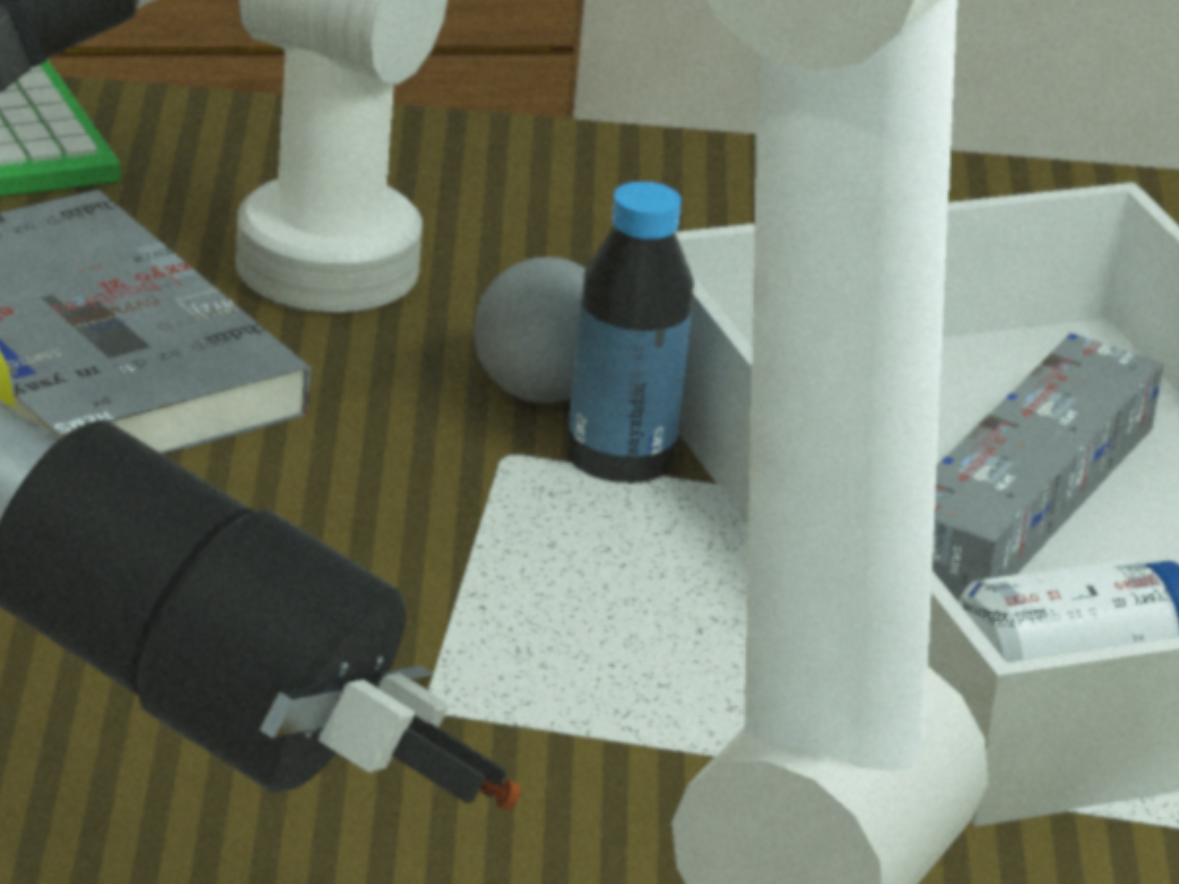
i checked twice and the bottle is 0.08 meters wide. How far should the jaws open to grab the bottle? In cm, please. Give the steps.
True size ≈ 8.0 cm (given)
There's nothing to calculate: the width is 8.0 cm.
